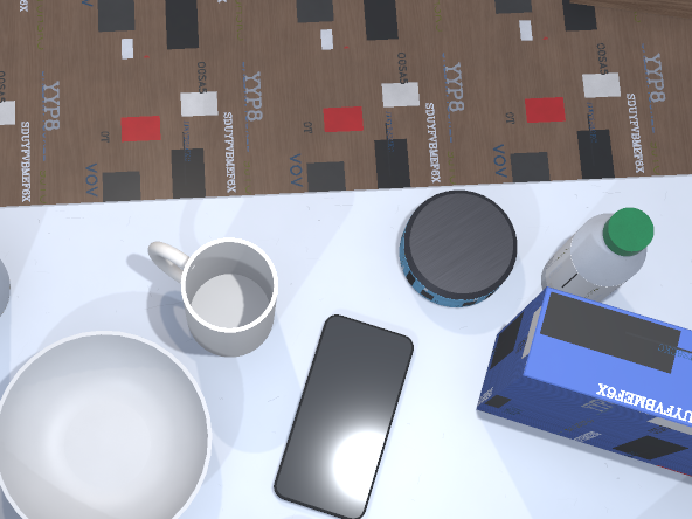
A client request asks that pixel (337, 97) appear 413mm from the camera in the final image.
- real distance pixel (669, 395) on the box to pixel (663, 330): 42mm
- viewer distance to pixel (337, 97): 1986mm
